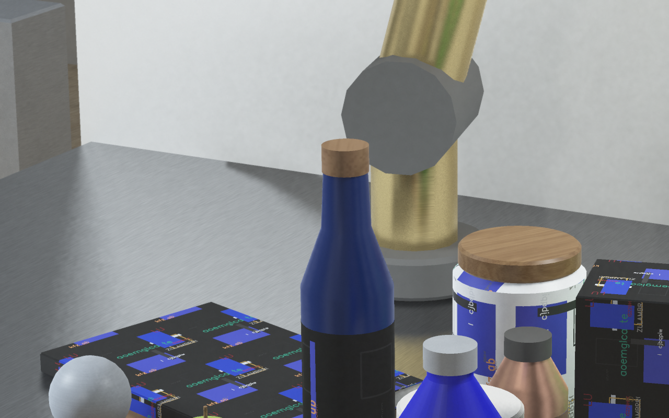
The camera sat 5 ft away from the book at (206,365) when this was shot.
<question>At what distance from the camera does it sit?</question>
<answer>From what you told me, 5 ft.</answer>
